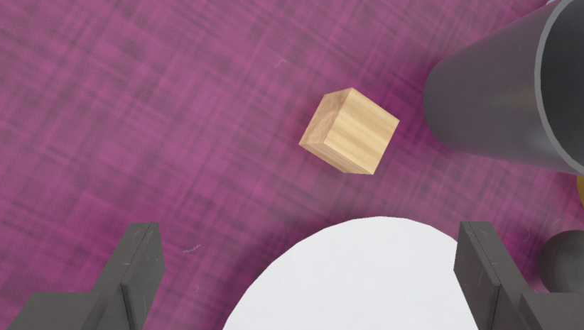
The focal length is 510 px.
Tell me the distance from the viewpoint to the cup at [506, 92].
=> The depth is 0.208 m.
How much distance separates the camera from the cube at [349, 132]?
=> Depth: 0.226 m.
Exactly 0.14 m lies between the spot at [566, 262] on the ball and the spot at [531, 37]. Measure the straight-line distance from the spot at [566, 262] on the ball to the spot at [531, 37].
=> The answer is 0.14 m.
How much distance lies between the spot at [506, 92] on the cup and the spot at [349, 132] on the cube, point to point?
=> Straight line: 0.066 m.
